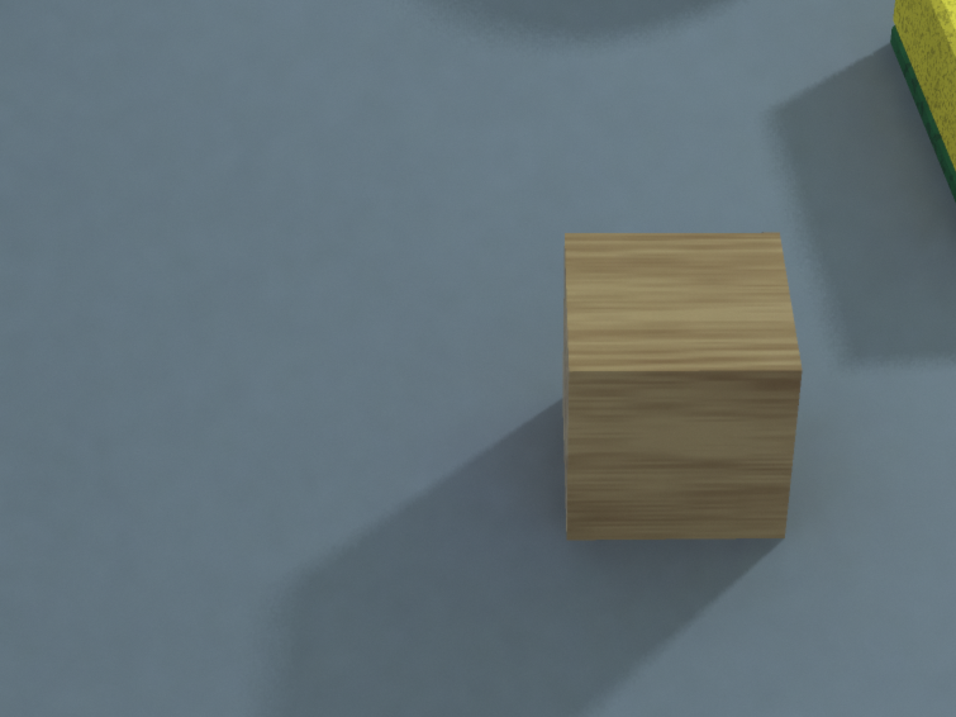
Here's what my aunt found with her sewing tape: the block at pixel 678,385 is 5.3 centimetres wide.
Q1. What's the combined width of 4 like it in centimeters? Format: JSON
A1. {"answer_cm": 21.2}

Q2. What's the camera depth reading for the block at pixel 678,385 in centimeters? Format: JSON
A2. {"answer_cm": 47.8}

